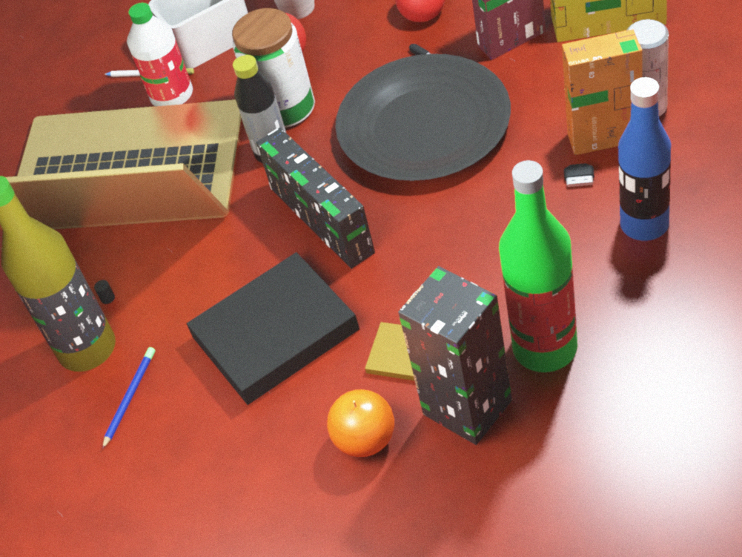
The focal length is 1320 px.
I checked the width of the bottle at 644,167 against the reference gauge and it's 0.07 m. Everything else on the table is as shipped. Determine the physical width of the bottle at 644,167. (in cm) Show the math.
Actual size = 7.0 cm (as stated)
There's nothing to calculate: the width is 7.0 cm.
